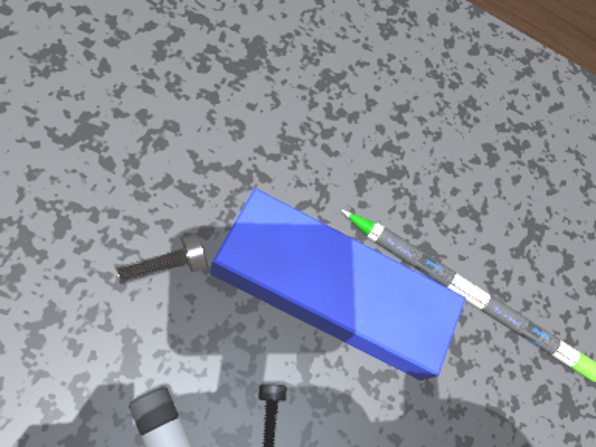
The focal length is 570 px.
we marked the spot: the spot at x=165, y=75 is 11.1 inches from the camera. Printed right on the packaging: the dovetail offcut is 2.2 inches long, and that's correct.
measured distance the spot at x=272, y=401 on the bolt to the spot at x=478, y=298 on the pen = 4.2 inches
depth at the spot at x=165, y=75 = 11.1 inches
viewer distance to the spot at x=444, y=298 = 9.6 inches
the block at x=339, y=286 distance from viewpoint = 9.3 inches
